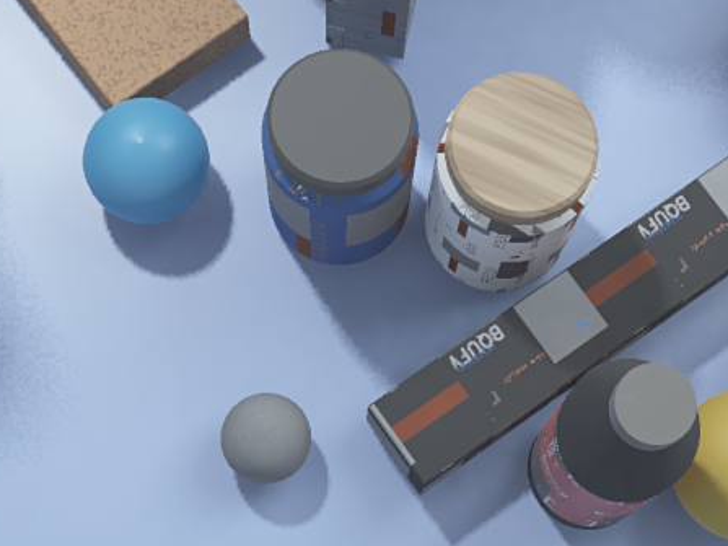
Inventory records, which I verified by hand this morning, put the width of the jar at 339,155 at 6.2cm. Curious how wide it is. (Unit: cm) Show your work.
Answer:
Physical size = 6.2 cm, as given
So the width is 6.2 cm.
